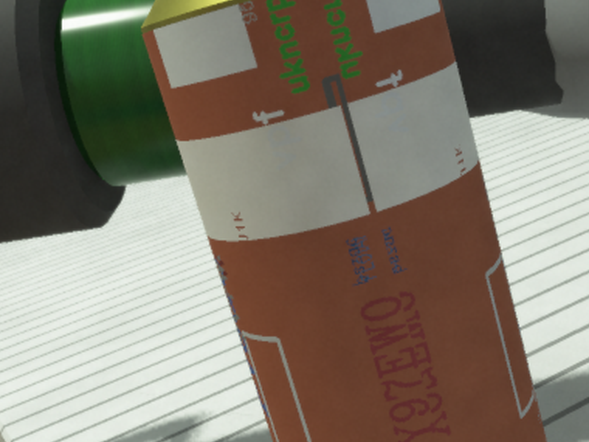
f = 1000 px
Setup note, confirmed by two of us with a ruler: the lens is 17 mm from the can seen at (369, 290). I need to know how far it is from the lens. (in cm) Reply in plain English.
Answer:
Roughly 17 centimeters. The 17 mm figure must have the wrong number or unit.
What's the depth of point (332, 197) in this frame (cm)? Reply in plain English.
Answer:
16 centimeters.
